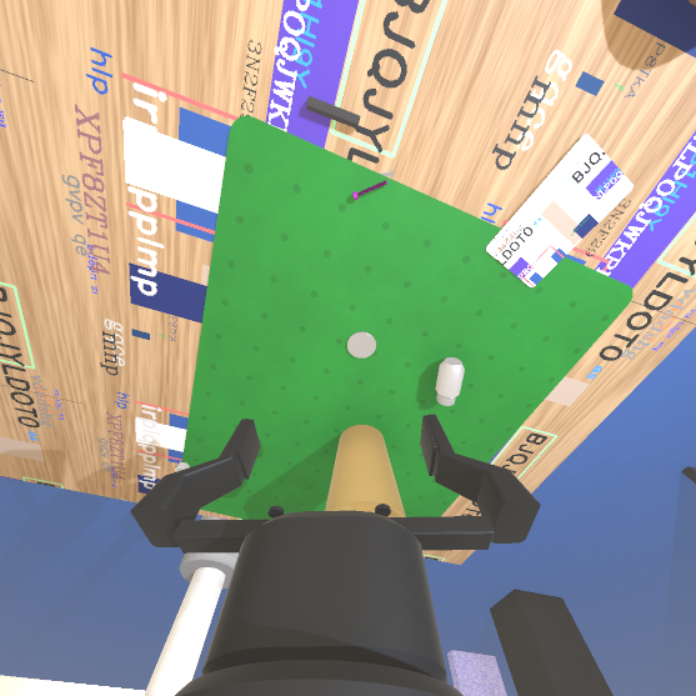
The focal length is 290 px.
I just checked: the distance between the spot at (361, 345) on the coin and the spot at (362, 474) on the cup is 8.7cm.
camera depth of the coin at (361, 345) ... 20.3cm
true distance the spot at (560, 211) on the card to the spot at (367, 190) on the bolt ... 11cm
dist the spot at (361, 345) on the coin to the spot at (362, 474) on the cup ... 8.7cm
